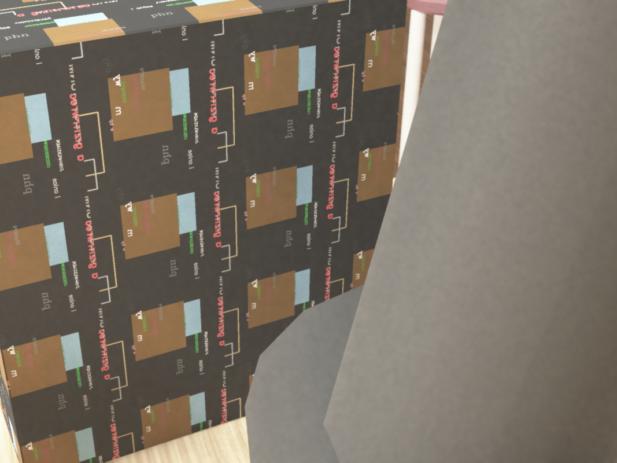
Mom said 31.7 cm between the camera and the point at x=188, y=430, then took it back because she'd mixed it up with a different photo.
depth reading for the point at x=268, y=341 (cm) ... 44.5
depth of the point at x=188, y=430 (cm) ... 45.1
